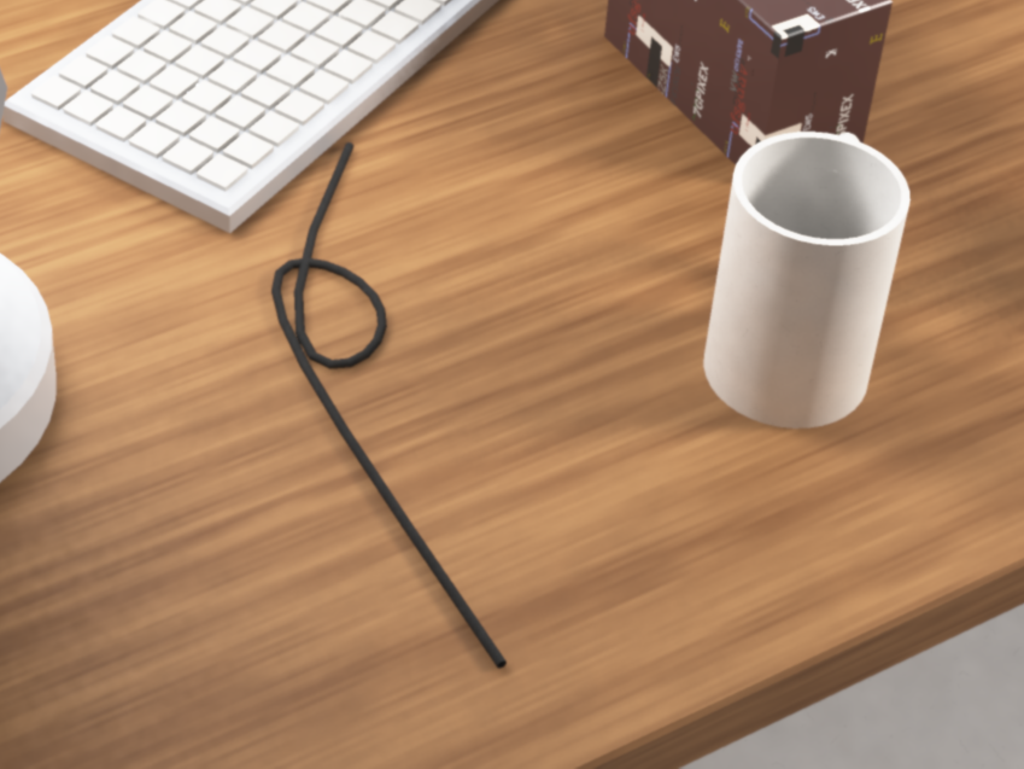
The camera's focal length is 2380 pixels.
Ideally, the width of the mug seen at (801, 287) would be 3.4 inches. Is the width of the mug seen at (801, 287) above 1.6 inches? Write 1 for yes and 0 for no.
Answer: 1
